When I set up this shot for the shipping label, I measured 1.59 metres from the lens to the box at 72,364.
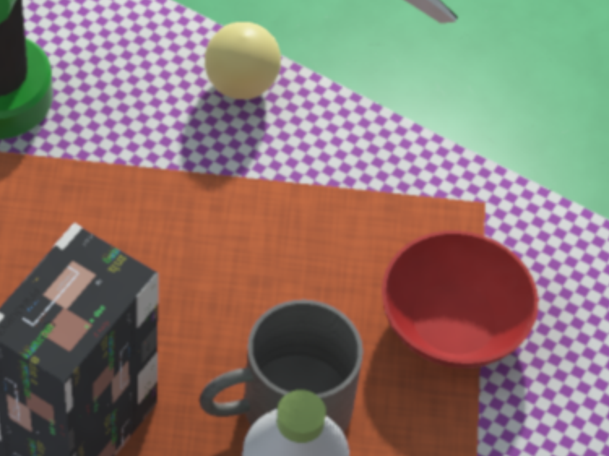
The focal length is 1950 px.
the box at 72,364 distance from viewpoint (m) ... 1.59
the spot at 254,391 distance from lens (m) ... 1.77
